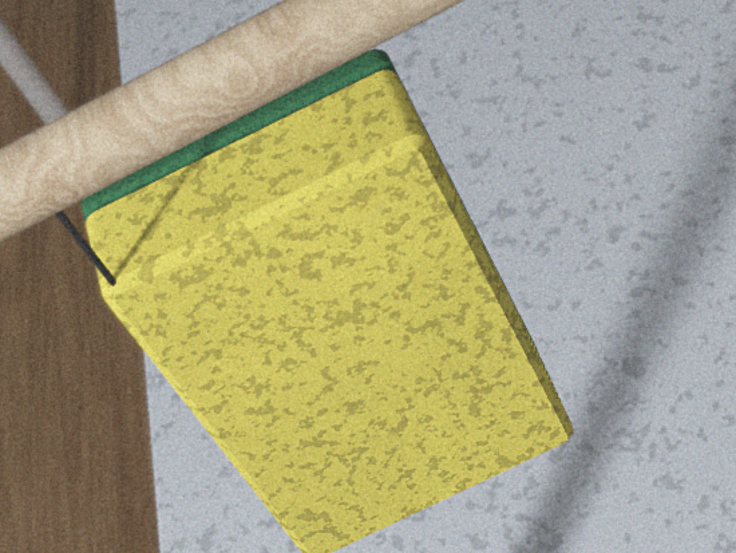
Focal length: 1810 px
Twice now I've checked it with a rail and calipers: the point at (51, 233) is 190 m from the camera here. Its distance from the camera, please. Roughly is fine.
190 m can't be right. It looks like about 189 cm.
